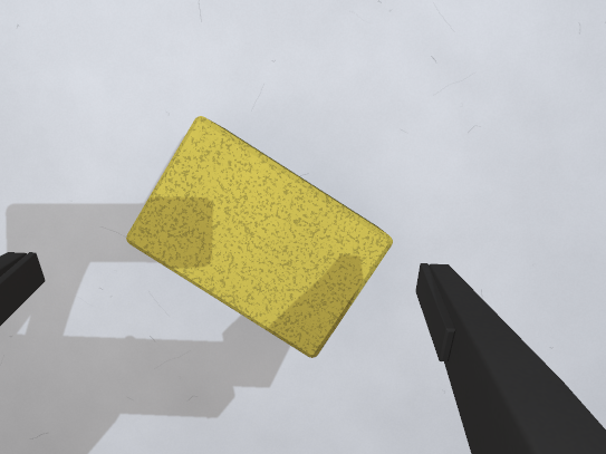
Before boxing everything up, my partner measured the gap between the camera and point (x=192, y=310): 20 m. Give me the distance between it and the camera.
That 20 m doesn't fit this picture. I'd estimate 20.2 cm.

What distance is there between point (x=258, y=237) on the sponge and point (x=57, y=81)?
approx. 12.2 cm

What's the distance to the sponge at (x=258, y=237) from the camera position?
approx. 16.1 cm

